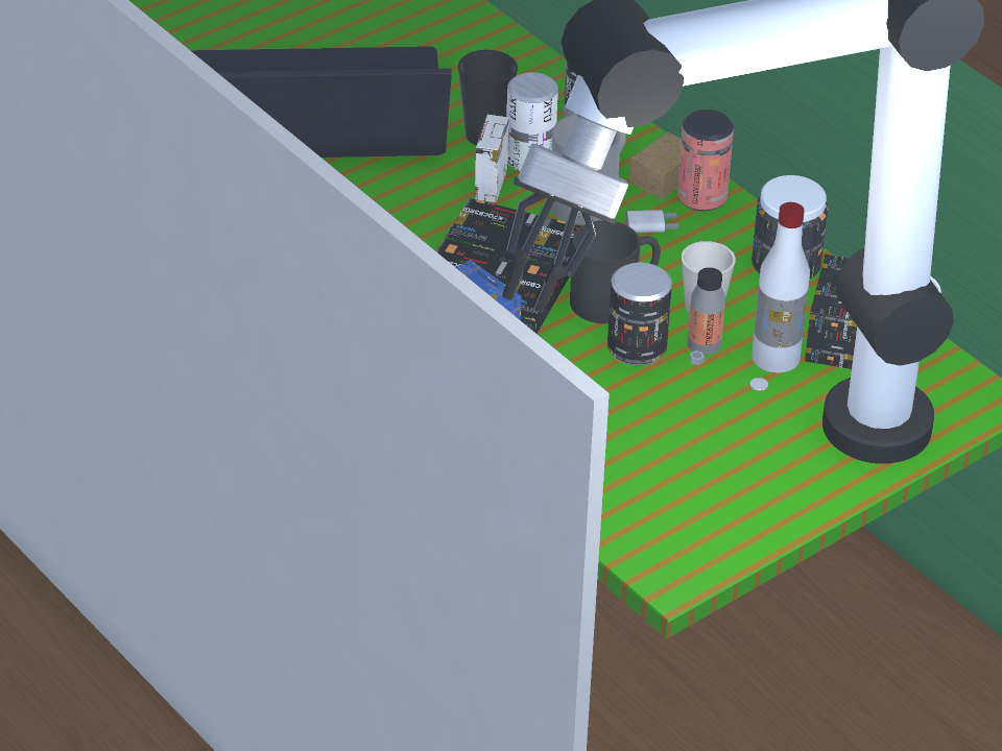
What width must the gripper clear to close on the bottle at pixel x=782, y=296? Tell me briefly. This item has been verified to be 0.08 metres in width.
The physical width of the bottle at pixel x=782, y=296 comes out to 0.08 metres.
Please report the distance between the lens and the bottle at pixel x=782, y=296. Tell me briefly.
The bottle at pixel x=782, y=296 is at a depth of 5.21 metres.
